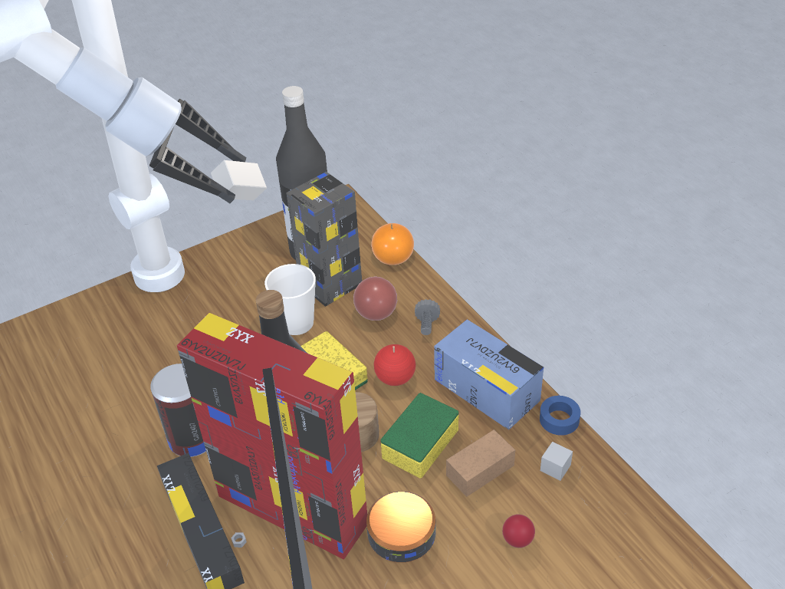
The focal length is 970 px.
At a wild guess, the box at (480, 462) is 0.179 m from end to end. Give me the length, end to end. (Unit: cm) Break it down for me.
Depth: about 125.6 cm
Endpoints: (452, 481), (508, 443)
Span in the image = sqrt((508 - 452)^2 + (481 - 443)^2) = 68 px
True span = depth * span in the image / focal length = 125.6 * 68 / 970 = 8.8 cm
